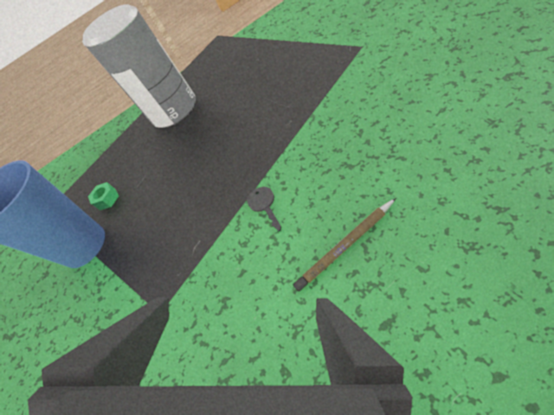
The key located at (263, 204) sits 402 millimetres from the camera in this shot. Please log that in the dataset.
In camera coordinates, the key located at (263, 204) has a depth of 402 millimetres.
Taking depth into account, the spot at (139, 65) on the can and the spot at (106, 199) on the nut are 196 millimetres apart.
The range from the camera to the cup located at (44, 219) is 387 millimetres.
